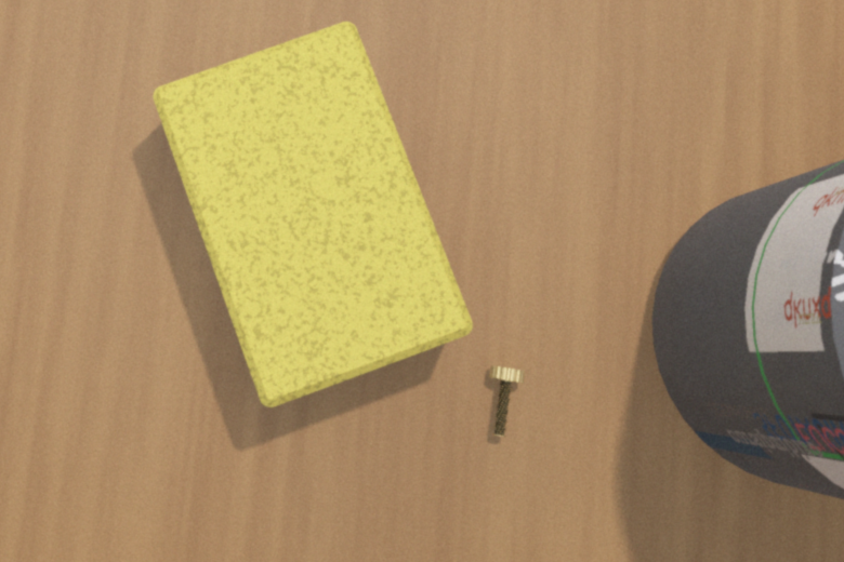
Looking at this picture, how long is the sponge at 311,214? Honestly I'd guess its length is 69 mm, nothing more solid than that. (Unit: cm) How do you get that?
Depth ≈ 29.1 cm
Opposite edges: (252, 54), (369, 370)
Size in pixels = sqrt((369 - 252)^2 + (370 - 54)^2) = 337 px
Focal length ≈ 1110 px
True size = depth * size in pixels / focal length = 29.1 * 337 / 1110 = 8.8 cm
